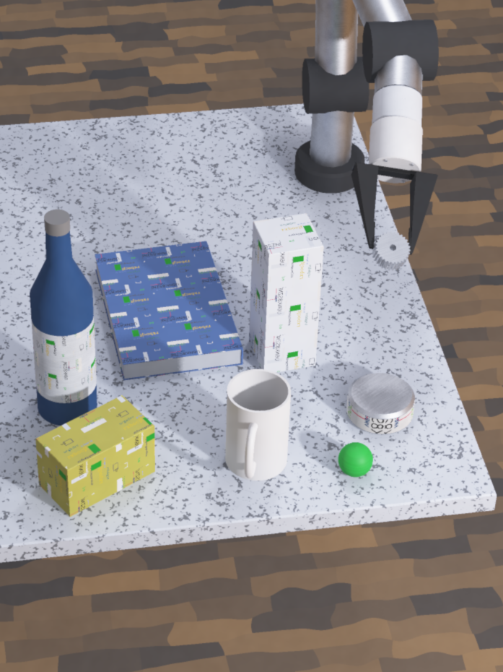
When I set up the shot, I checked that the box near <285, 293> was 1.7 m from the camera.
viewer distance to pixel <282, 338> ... 1.7 m.
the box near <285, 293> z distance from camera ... 1.7 m.
